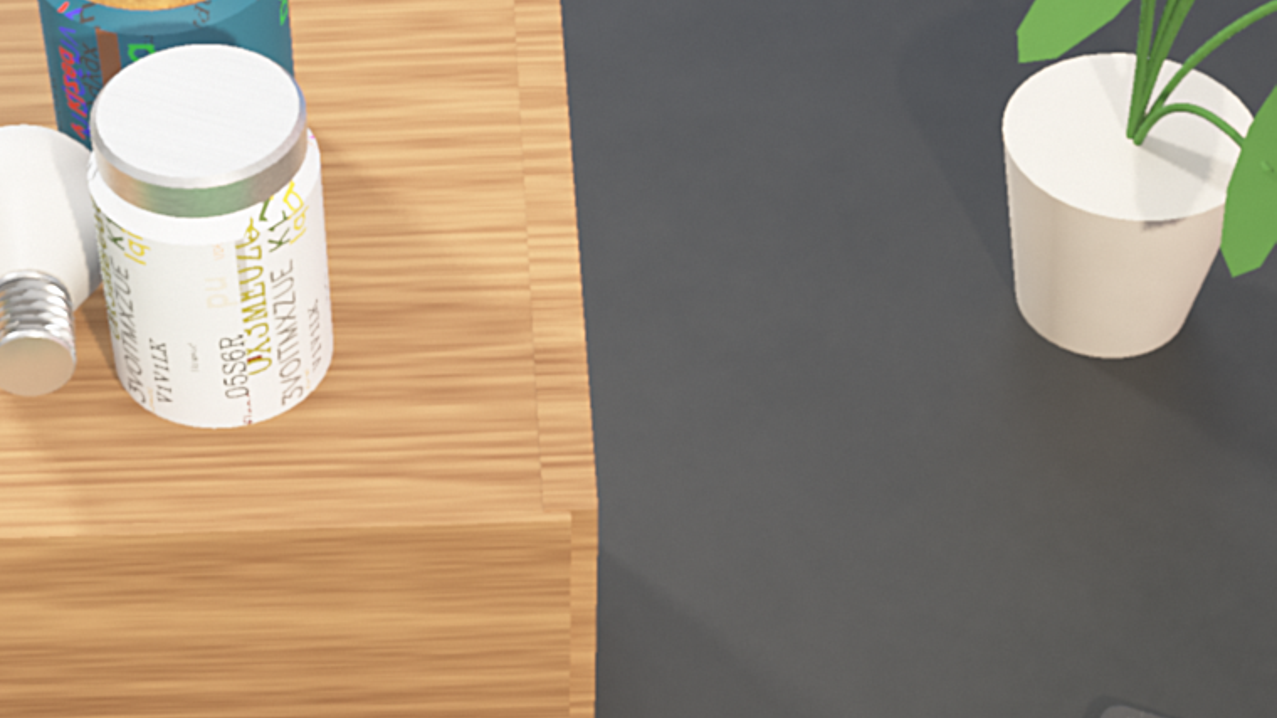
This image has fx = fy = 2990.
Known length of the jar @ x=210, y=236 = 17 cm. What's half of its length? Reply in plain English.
It works out to 8.5 cm.
